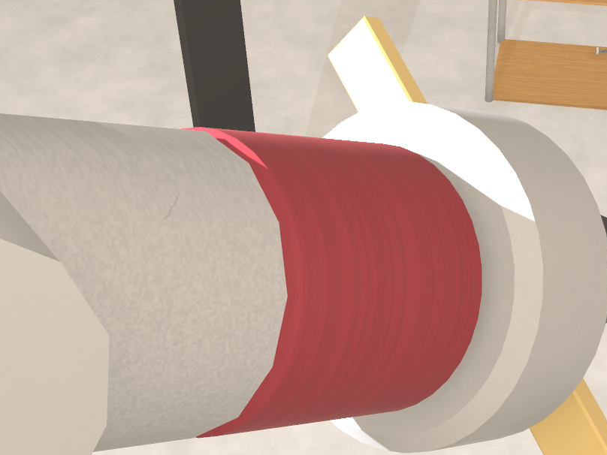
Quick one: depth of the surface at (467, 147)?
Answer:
239 millimetres
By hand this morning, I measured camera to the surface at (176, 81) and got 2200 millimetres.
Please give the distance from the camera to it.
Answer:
2200 millimetres
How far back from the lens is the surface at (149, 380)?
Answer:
184 millimetres
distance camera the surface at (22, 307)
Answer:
145 millimetres
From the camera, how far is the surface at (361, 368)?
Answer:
217 millimetres
